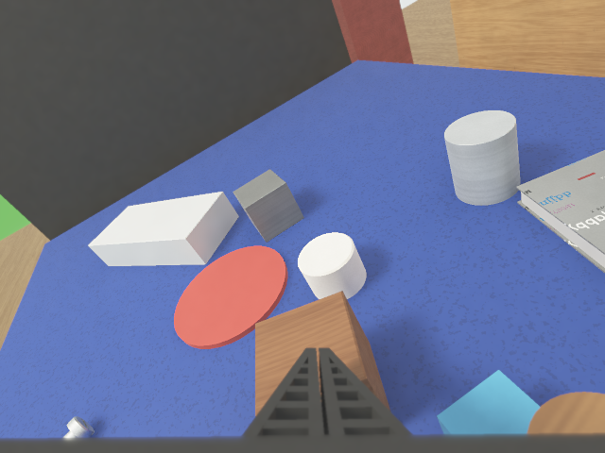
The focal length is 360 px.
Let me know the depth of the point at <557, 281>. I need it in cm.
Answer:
around 17.6 centimetres
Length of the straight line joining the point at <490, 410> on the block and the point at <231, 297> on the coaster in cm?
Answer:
around 17.8 centimetres
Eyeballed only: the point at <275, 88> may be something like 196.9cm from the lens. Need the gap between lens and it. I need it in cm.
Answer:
around 60.9 centimetres
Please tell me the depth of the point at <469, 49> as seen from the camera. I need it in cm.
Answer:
around 65.1 centimetres
